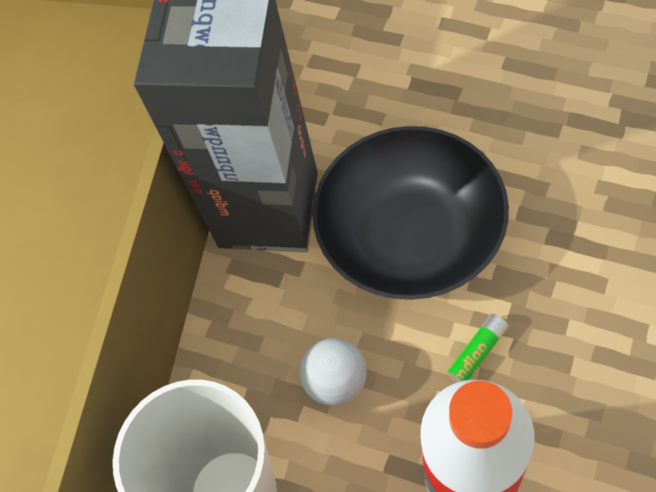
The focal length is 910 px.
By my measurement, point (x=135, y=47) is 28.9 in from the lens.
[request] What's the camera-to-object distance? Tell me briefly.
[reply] The depth is 28.9 in.
